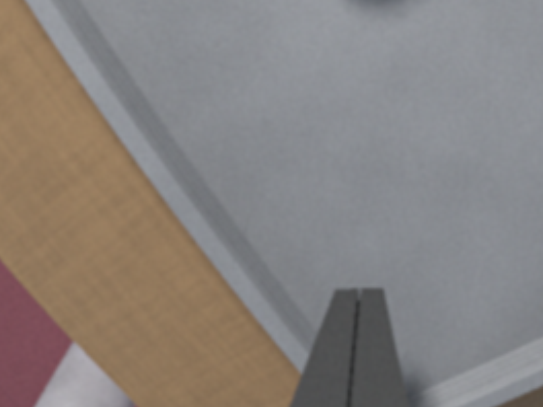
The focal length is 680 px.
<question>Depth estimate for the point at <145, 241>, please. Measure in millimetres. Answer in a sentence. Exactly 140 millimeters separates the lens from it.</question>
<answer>The distance from the camera to the point at <145, 241> is 140 millimeters.</answer>
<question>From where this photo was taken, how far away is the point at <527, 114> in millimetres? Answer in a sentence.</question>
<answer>The distance from the camera to the point at <527, 114> is 113 millimeters.</answer>
